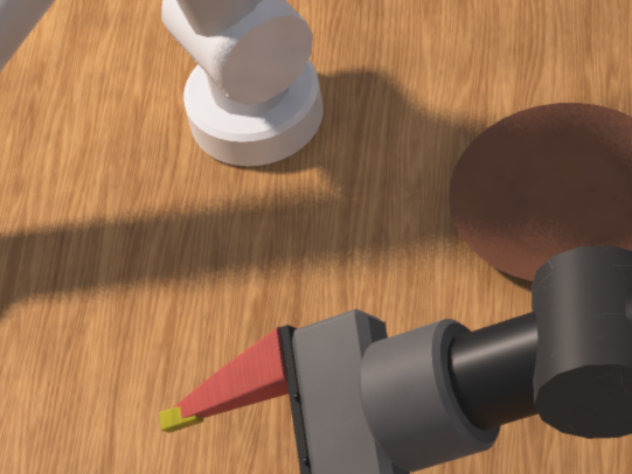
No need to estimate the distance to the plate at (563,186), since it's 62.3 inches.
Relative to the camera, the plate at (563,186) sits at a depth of 62.3 inches.
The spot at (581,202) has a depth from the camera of 61.9 inches.
